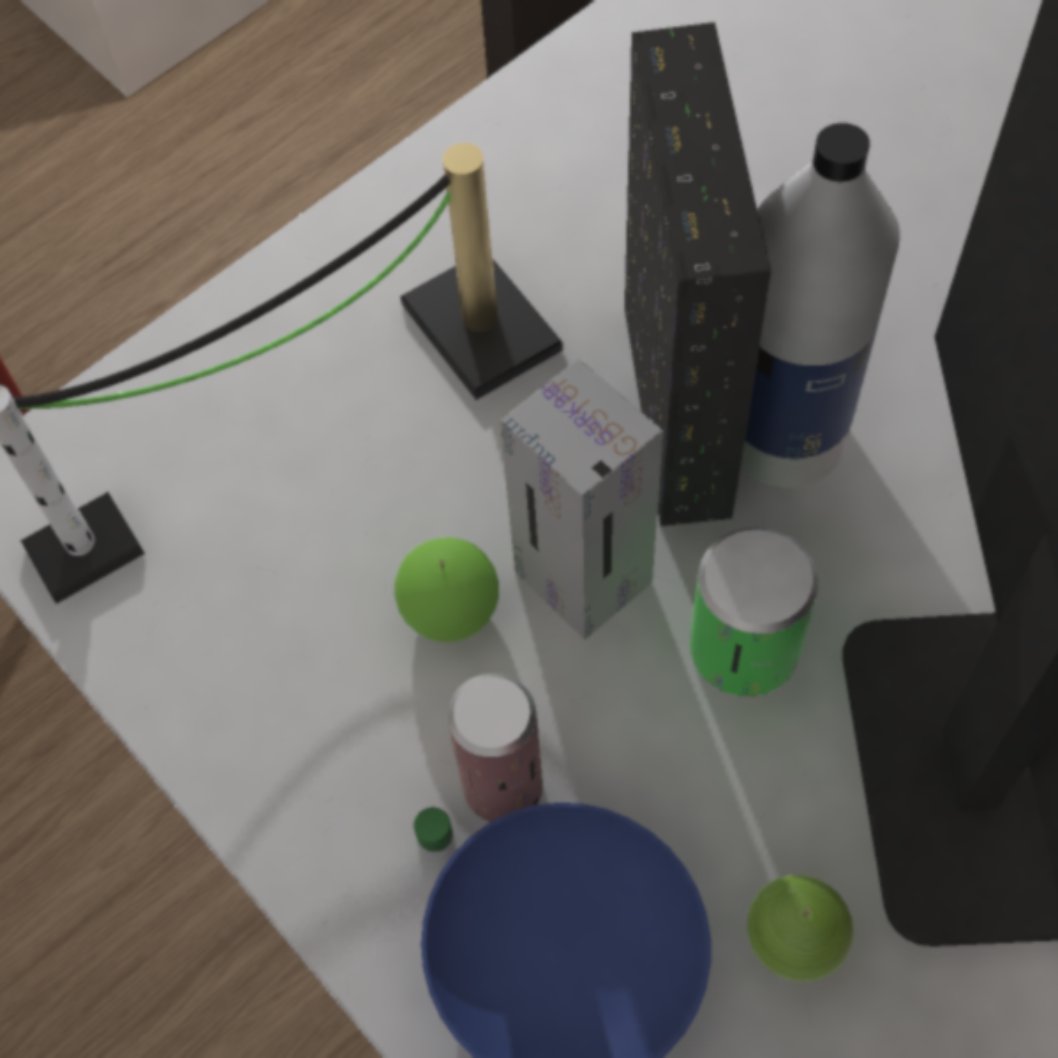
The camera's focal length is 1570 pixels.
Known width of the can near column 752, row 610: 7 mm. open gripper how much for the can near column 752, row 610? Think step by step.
7 mm can't be right, so I'll go by the picture.
Distance from the camera ≈ 97.7 cm
Opposite edges: (696, 600), (808, 623)
Apparent size = √((808 − 696)² + (623 − 600)²) = 114 px
True size = distance from the camera × apparent size ÷ focal length = 97.7 × 114 ÷ 1570 = 7.1 cm
